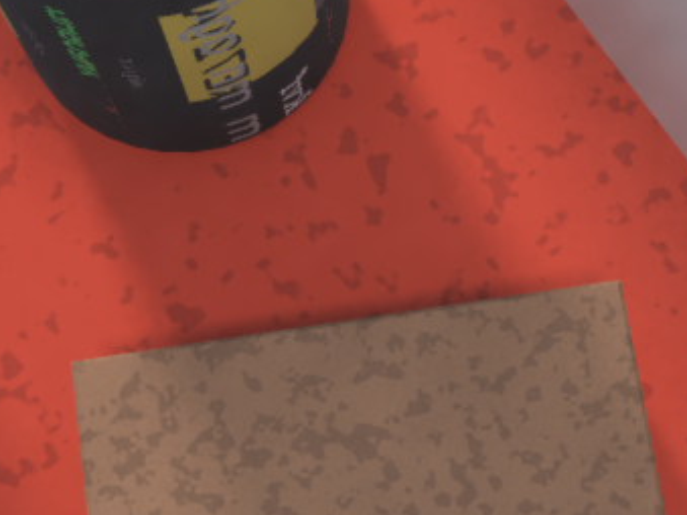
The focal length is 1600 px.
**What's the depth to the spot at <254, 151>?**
Approximately 329 mm

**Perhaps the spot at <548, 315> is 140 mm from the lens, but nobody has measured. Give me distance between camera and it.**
Approximately 279 mm

